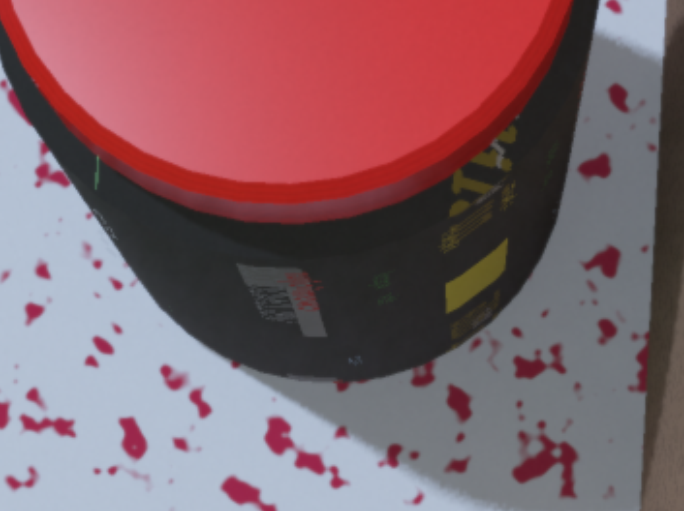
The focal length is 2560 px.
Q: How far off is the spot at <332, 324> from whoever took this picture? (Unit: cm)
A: 35.6 cm
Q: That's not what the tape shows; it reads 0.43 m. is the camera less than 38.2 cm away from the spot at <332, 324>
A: no
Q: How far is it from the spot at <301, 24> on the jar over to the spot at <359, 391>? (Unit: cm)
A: 16.3 cm
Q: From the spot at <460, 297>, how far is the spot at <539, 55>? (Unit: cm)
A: 9.7 cm
